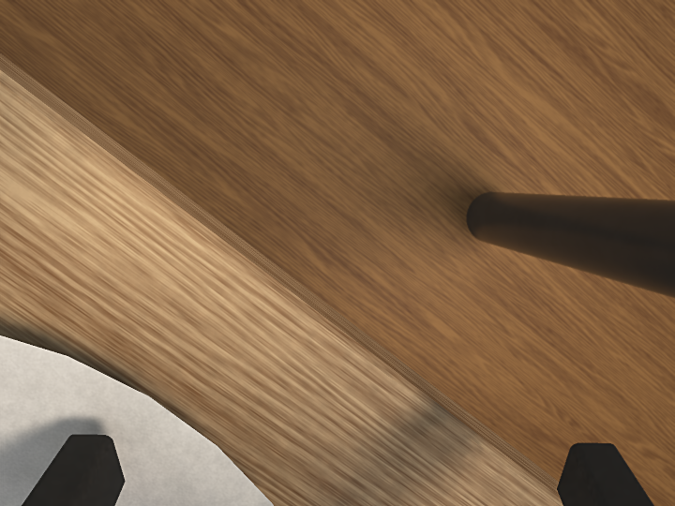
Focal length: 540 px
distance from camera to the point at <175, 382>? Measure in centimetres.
Around 14.1 cm
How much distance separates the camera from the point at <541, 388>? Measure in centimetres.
Around 100.3 cm
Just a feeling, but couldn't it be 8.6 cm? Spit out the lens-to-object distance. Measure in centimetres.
Around 100.3 cm
